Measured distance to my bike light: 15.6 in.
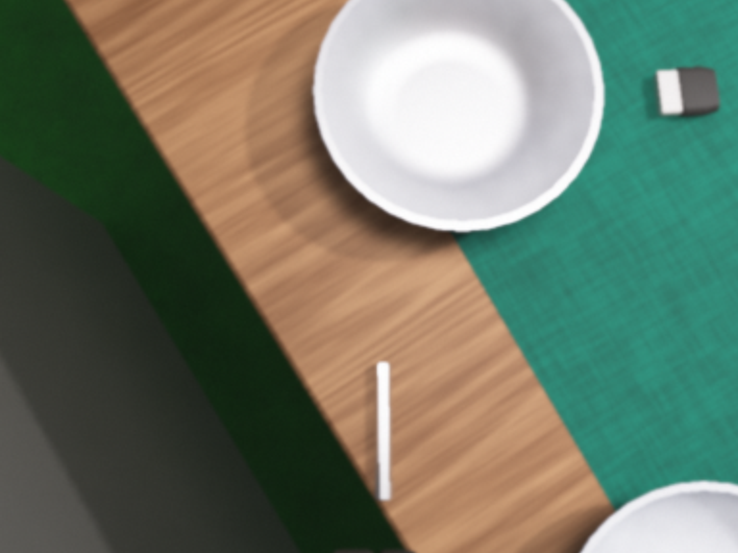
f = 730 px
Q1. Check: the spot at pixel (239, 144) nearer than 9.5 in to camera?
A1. No.

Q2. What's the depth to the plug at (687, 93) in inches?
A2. 13.7 in or so.

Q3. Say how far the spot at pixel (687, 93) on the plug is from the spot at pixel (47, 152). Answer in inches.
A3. About 41.1 in, straight-line.

